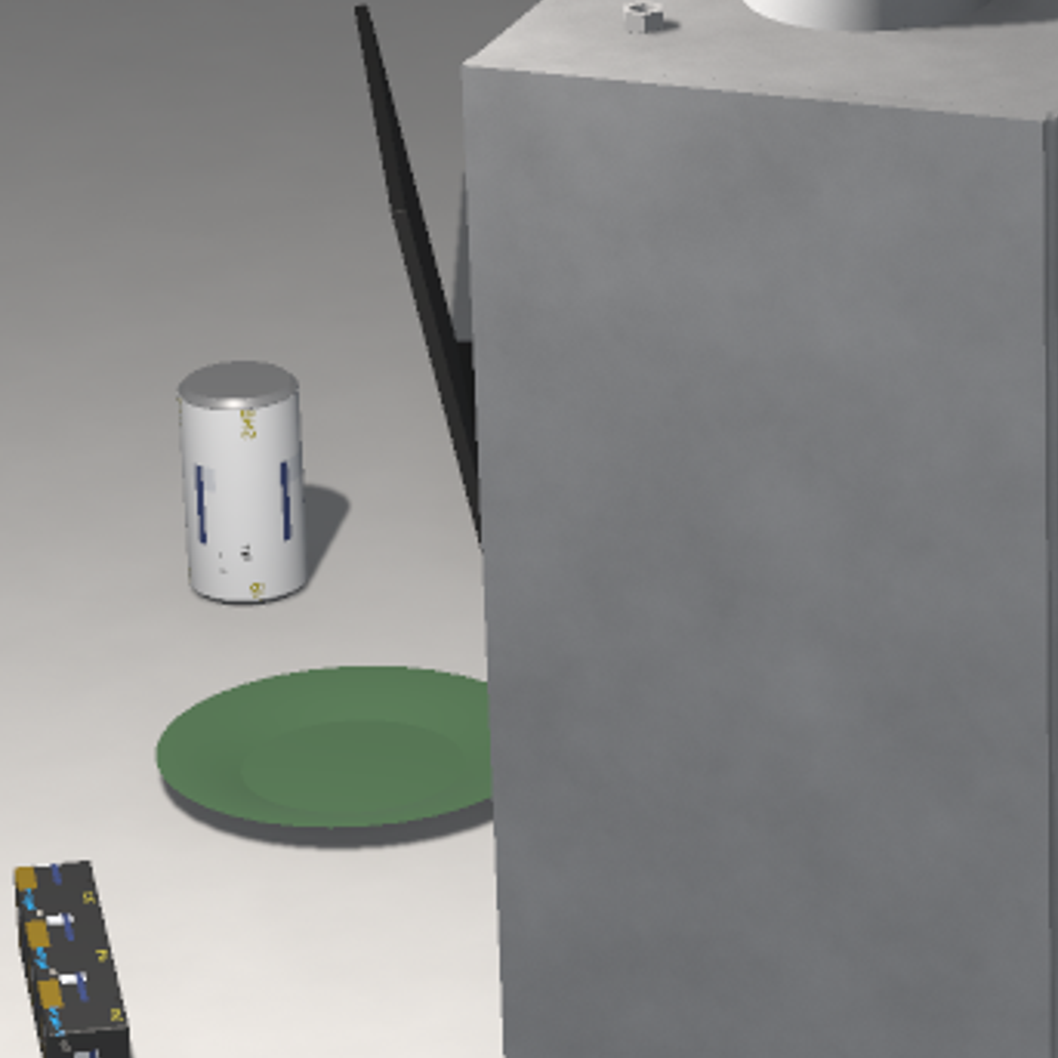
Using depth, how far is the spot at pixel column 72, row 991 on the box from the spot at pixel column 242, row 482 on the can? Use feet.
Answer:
Roughly 1.9 ft
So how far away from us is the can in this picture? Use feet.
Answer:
Roughly 12.6 ft
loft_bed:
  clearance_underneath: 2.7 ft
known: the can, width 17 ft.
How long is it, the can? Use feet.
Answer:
Roughly 0.4 ft
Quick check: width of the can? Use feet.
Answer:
About 0.2 ft, going by the photo. Is 17 ft a typo?
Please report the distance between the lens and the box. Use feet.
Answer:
Roughly 11 ft
